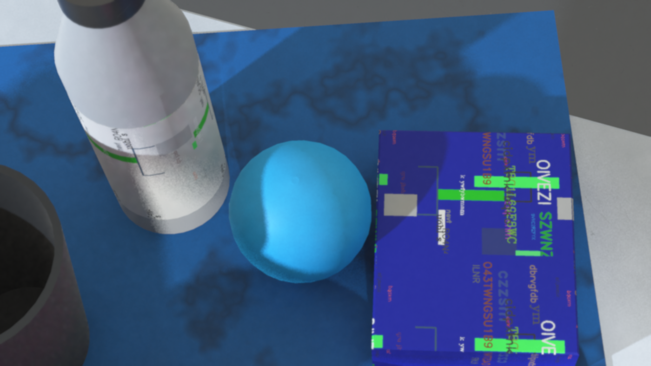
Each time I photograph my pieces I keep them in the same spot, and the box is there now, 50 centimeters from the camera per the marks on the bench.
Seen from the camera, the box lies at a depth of 50 centimeters.
